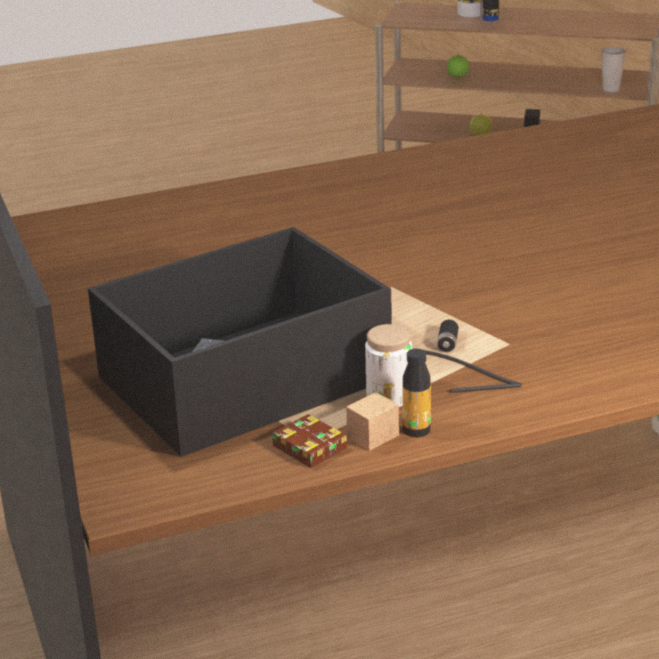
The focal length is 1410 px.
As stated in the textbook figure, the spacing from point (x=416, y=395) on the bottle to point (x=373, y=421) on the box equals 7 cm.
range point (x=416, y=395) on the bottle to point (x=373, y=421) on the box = 7 cm.
